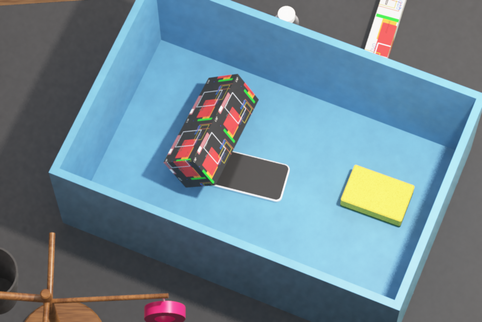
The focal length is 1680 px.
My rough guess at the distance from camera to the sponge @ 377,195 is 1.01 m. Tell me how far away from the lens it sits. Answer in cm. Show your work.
True size ≈ 7.7 cm
Edges: (369, 217), (384, 175)
Size in the image = √((384 − 369)² + (217 − 175)²) = 45 px
Depth = focal length × true size / size in the image = 1680 × 7.7 / 45 = 287.5 cm
